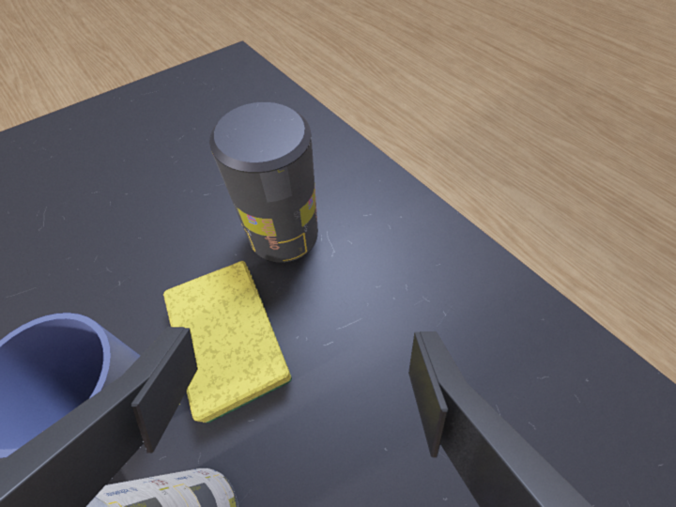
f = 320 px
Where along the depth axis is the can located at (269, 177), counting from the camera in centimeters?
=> 20.2 centimeters
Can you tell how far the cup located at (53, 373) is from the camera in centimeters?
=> 19.4 centimeters
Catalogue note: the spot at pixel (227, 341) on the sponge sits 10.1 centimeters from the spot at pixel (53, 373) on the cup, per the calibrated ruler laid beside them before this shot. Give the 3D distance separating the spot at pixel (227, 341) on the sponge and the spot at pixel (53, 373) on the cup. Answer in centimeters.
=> 10.1 centimeters
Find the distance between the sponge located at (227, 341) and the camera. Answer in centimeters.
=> 24 centimeters
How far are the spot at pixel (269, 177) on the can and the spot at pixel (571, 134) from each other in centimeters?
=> 182.5 centimeters
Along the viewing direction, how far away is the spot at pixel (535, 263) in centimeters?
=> 117.4 centimeters
